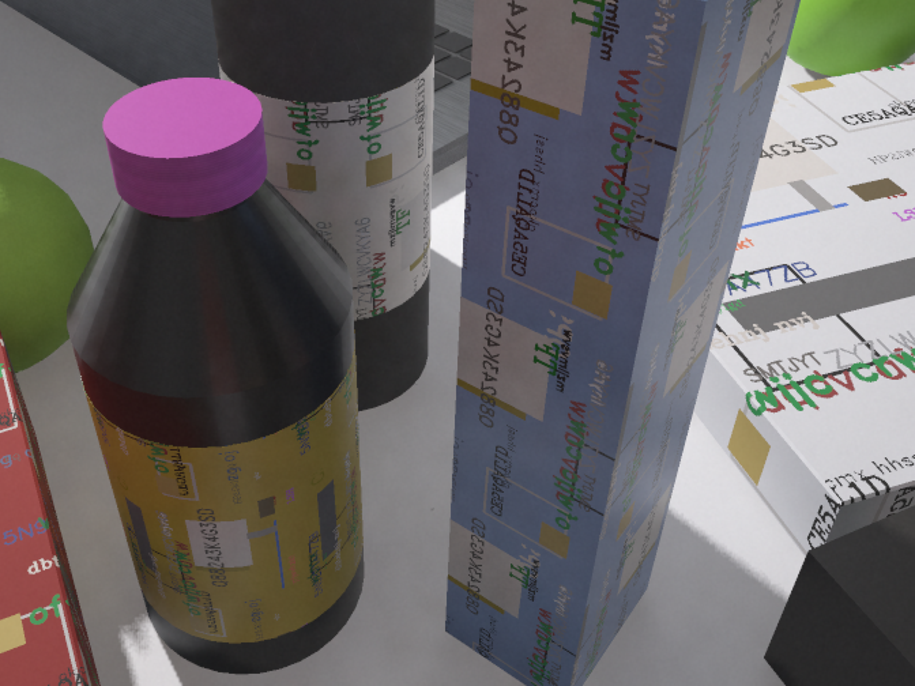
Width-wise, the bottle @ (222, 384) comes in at 5.8cm.
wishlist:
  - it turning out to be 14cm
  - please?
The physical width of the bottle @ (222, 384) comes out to 5.8cm.
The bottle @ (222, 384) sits 19.8cm from the camera.
